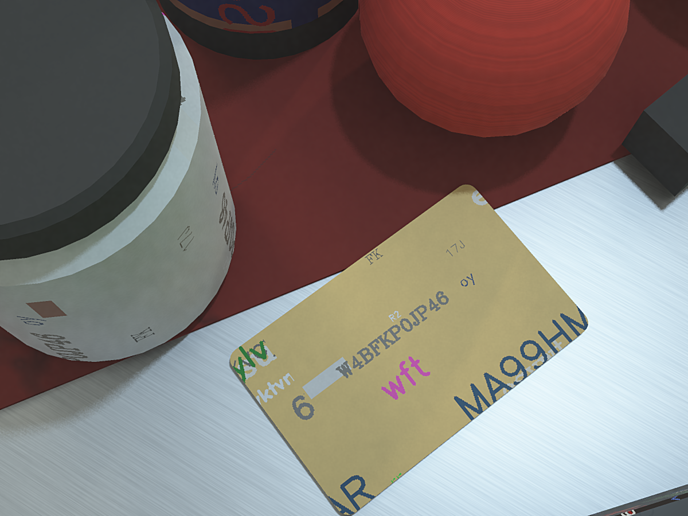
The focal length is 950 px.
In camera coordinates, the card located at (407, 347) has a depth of 260 mm.
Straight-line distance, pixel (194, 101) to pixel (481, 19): 73 mm.
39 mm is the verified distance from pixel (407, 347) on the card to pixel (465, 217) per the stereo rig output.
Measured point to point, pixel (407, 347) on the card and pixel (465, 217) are 39 mm apart.
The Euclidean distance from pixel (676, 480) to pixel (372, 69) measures 136 mm.
